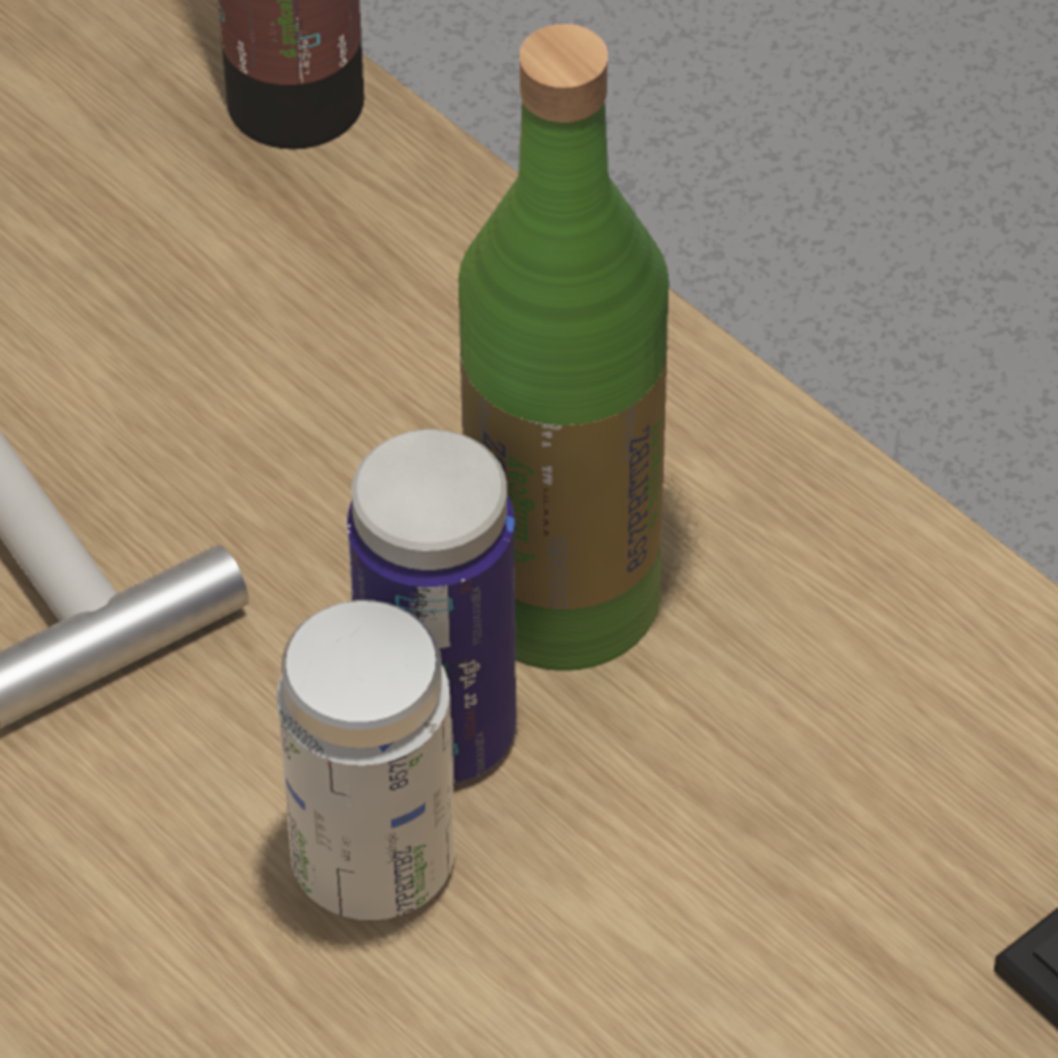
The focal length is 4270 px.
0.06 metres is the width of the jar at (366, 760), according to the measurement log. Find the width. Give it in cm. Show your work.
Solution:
Real size = 6.0 cm (from the question)
No estimate is needed, so the answer is 6.0 cm.
